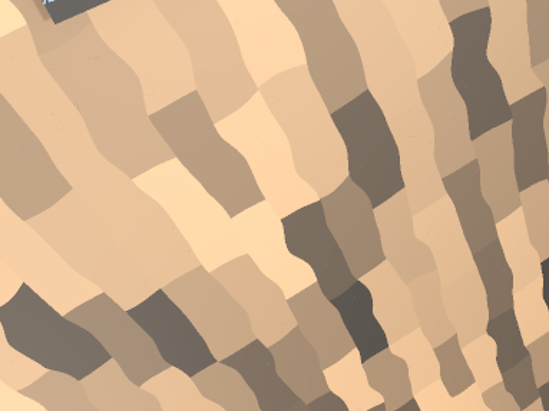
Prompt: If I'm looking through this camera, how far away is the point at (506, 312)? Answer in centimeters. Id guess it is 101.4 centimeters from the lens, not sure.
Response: 80.5

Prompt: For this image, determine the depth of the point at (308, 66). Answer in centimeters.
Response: 51.9

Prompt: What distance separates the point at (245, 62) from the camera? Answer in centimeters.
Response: 49.8

